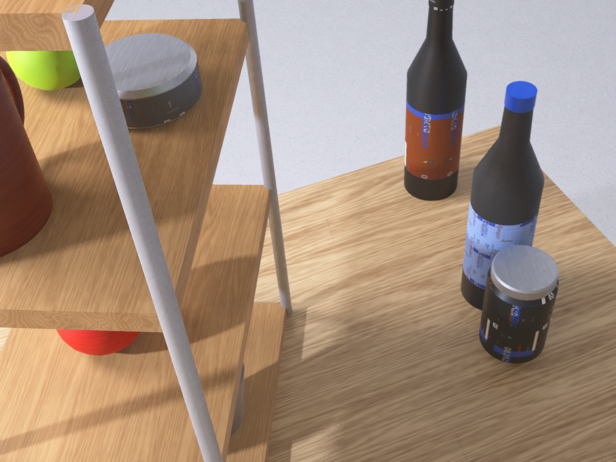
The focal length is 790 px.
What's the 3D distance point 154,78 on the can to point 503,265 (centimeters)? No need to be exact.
45 centimetres
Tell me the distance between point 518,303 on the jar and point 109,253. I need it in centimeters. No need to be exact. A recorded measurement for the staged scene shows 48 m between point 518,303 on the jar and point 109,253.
I think there's been a mix-up: it looks like 48 centimetres, not 48 m.
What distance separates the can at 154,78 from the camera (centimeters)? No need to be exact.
57 centimetres
